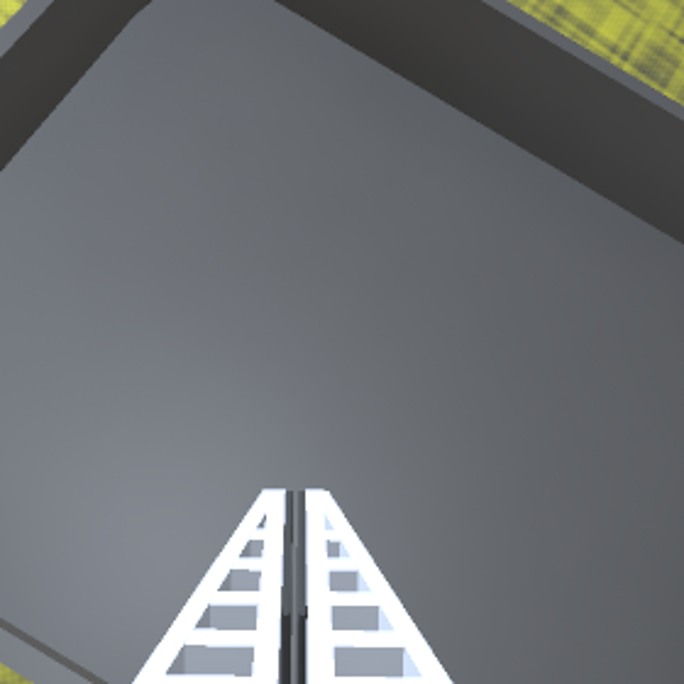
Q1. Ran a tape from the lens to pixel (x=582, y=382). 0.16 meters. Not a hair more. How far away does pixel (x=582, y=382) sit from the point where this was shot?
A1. From what you told me, 0.16 meters.

